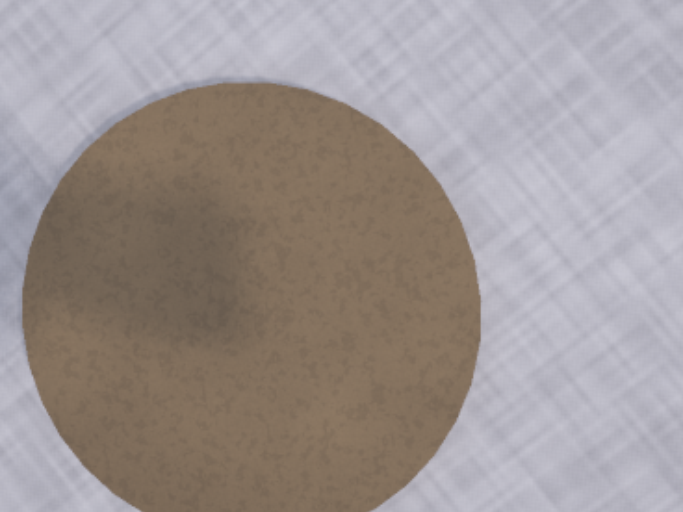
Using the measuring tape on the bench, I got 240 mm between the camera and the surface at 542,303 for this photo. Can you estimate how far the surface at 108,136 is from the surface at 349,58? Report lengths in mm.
Straight line: 70 mm.
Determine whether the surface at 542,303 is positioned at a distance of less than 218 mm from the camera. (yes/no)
no
